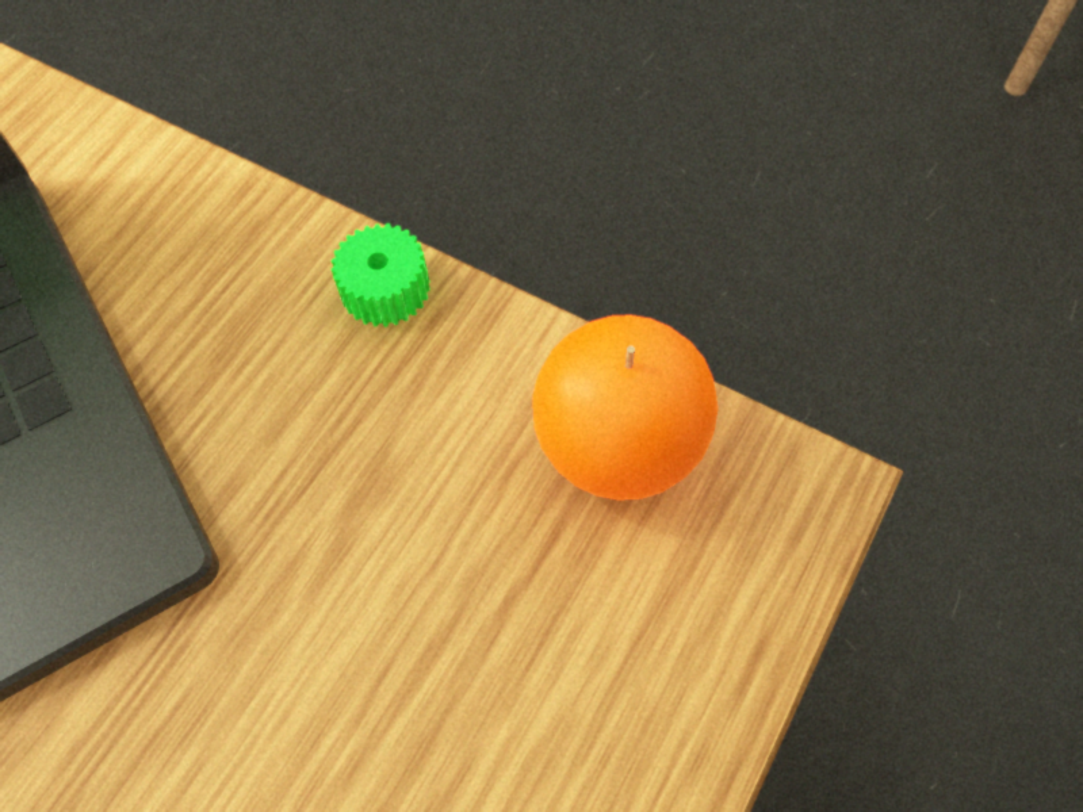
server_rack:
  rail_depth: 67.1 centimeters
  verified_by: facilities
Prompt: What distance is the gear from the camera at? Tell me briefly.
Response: 37.7 centimeters from the camera.

